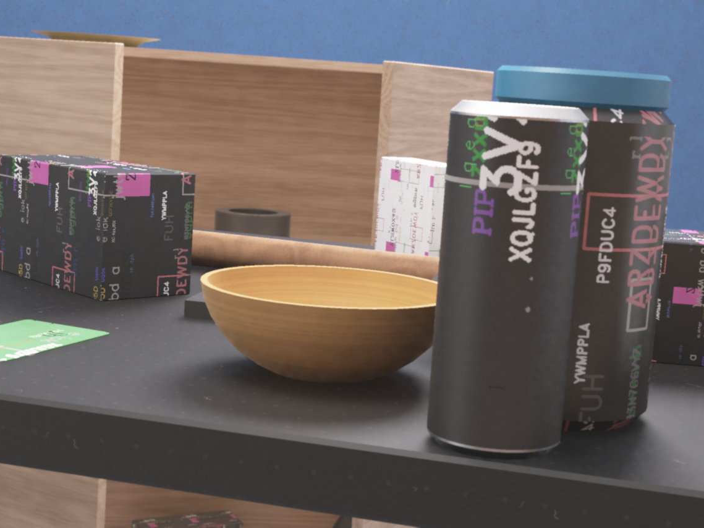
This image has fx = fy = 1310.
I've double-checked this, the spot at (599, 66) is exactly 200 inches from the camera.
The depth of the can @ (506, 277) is 26.6 inches.
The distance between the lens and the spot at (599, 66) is 200 inches.
